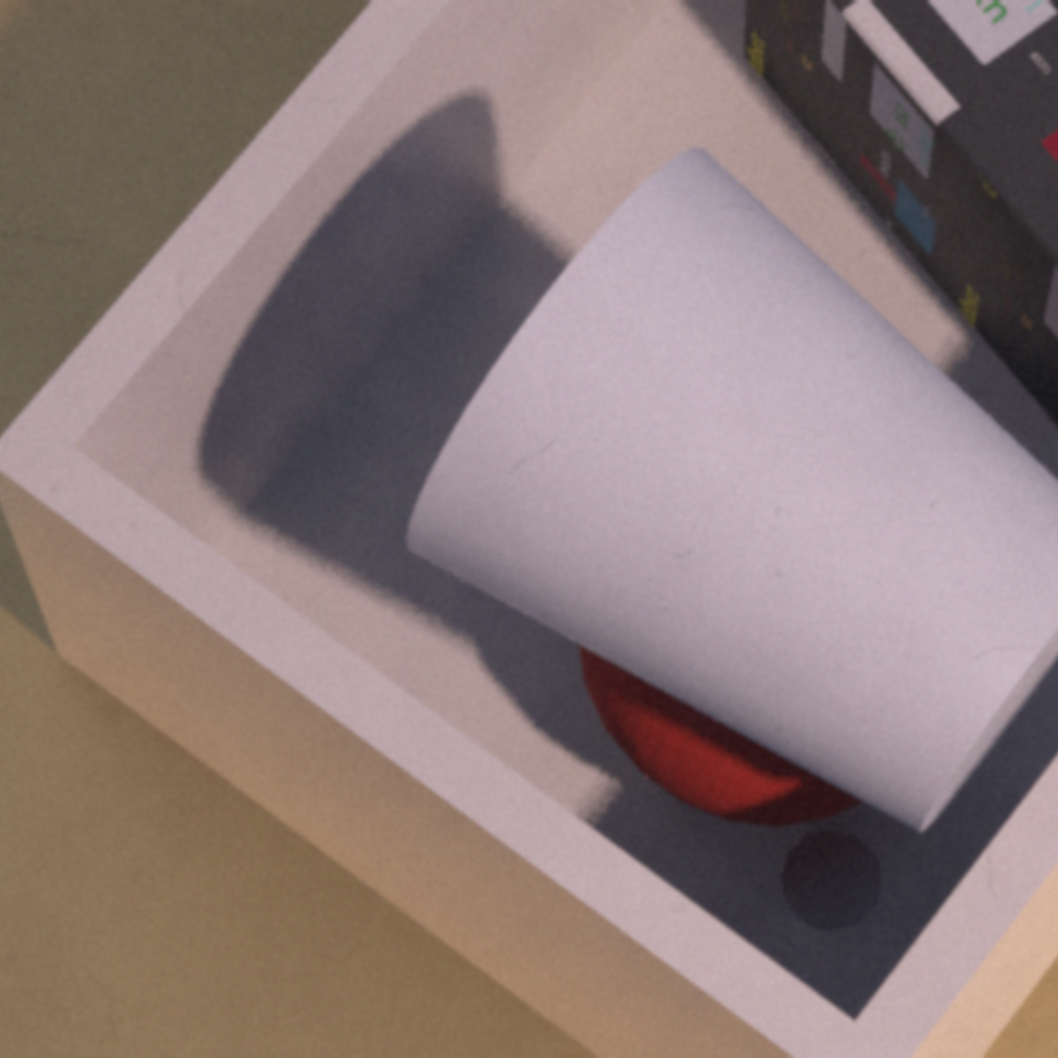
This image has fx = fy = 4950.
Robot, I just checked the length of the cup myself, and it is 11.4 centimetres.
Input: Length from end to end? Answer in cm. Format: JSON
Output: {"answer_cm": 11.4}
